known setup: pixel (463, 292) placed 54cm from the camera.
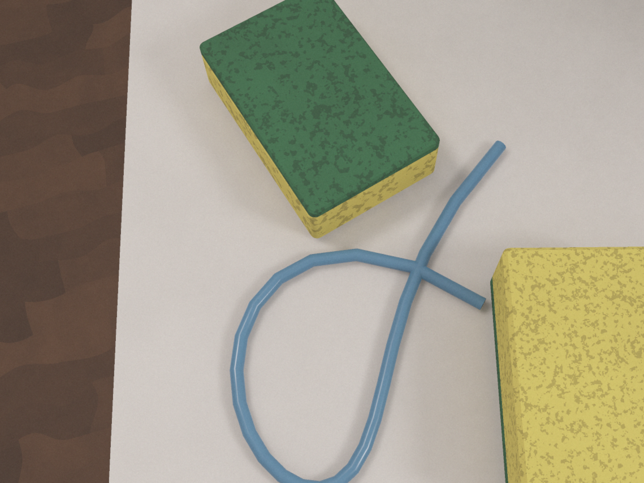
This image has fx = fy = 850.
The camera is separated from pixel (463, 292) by 54cm.
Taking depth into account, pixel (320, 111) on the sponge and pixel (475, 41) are 14.7cm apart.
